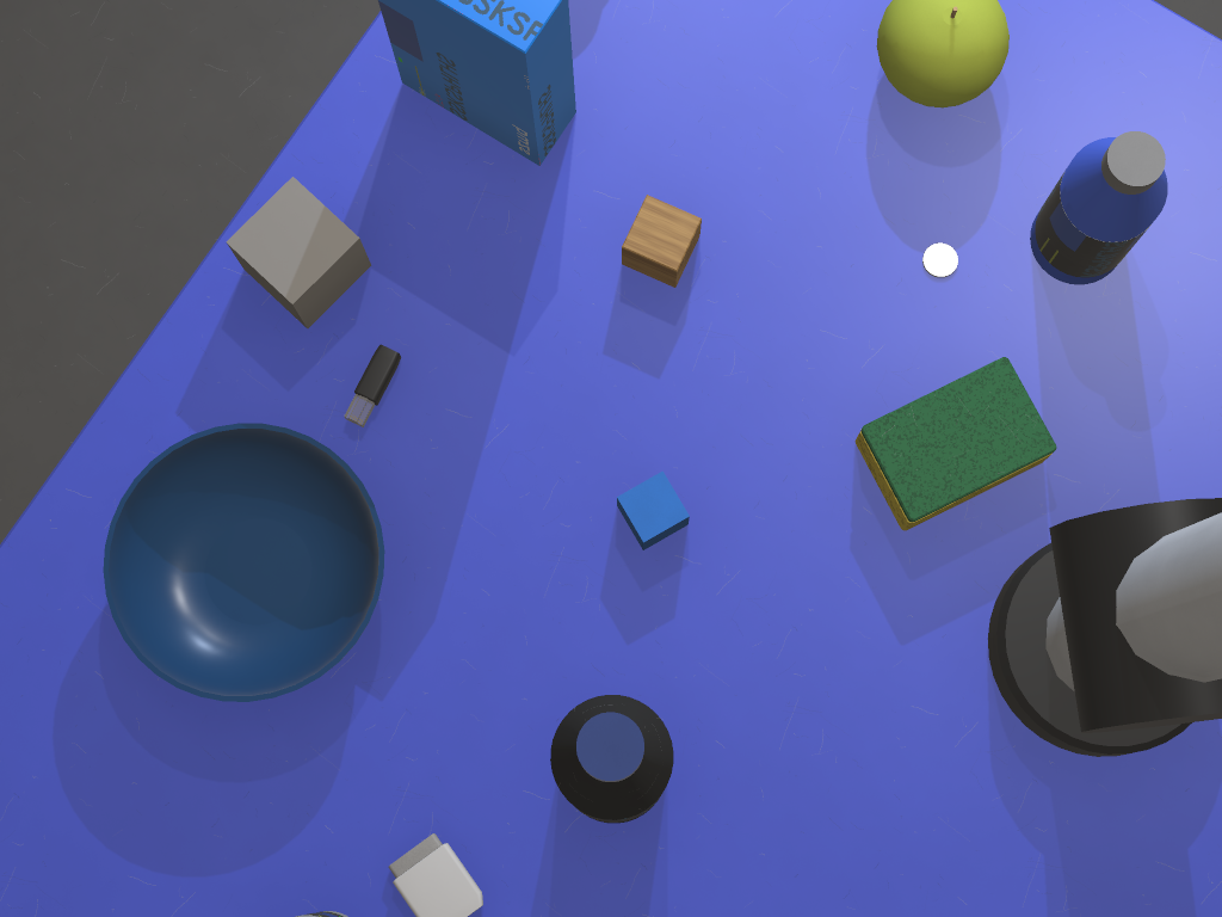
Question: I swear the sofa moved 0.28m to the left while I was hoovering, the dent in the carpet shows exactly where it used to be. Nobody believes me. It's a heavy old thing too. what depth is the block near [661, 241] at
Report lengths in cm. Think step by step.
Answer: True size ≈ 3.7 cm
Opposite edges: (631, 228), (690, 254)
Size in the image = √((690 - 631)² + (254 - 228)²) = 64 px
Focal length ≈ 1980 px
Distance = focal length × true size / size in the image = 1980 × 3.7 / 64 = 114.5 cm
